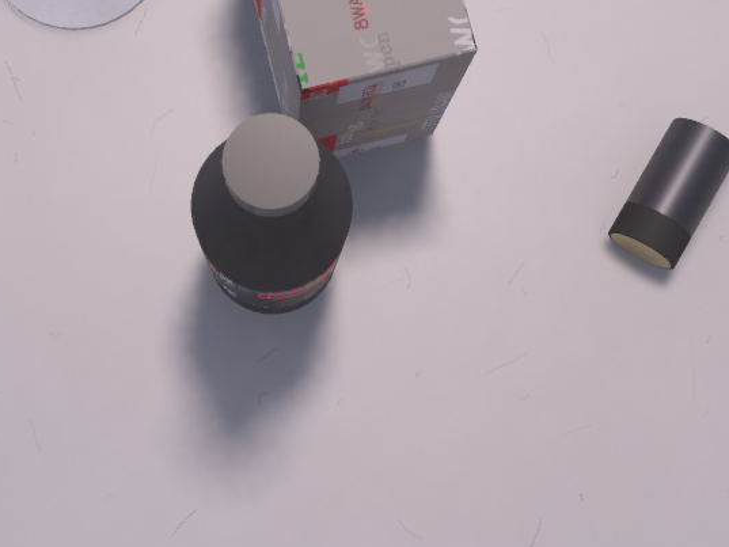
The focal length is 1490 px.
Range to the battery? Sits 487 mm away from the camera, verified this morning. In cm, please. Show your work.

Distance from the camera = 48.7 cm (from the question)
There's nothing to calculate: the depth is 48.7 cm.
